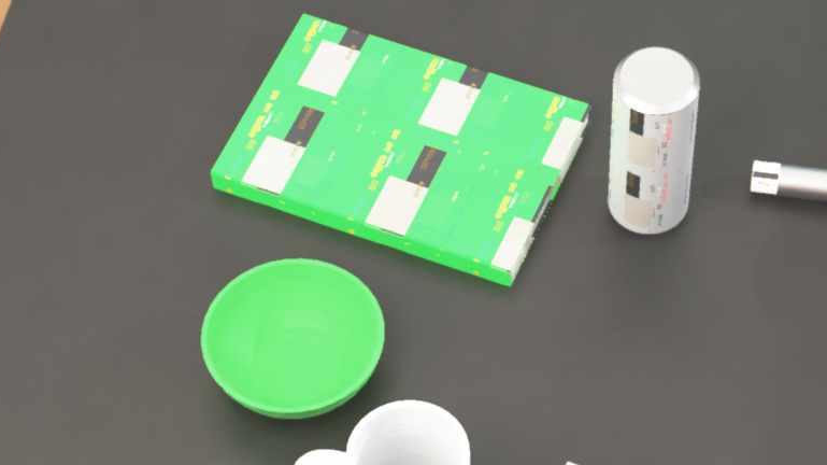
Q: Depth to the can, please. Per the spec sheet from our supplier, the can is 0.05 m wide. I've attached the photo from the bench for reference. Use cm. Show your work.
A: Actual size: about 5.0 cm (from the question)
Opposite edges: (611, 139), (693, 142)
Size in pixels = sqrt((693 - 611)^2 + (142 - 139)^2) = 82 px
Focal length: about 2310 px
Distance = focal length * actual size / size in pixels = 2310 * 5.0 / 82 = 140.9 cm
